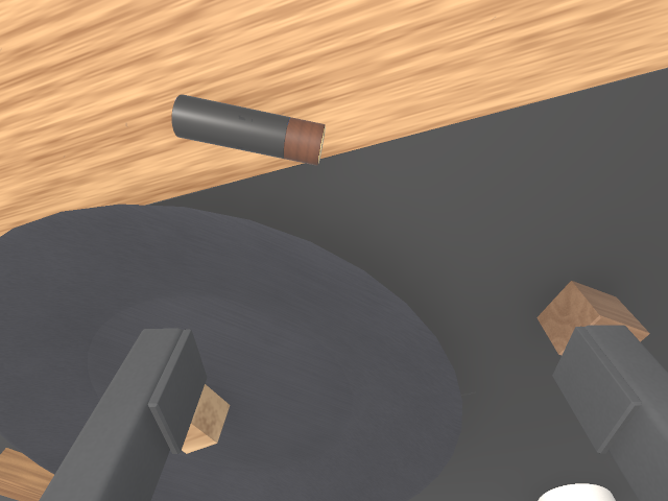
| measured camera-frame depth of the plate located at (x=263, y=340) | 19 cm |
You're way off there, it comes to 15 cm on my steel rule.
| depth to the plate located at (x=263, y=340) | 15 cm |
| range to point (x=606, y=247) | 12 cm |
